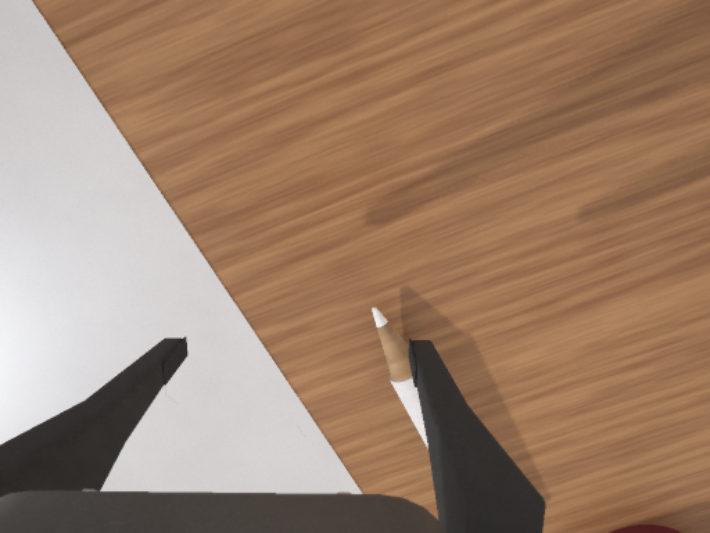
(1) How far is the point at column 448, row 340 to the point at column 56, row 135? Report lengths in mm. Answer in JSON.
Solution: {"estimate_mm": 161}
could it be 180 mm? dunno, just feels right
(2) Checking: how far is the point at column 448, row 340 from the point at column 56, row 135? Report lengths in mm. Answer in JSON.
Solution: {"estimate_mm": 161}
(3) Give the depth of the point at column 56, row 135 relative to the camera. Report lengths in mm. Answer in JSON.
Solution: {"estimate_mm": 181}
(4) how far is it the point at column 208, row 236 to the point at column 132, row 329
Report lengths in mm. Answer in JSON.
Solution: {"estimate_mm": 49}
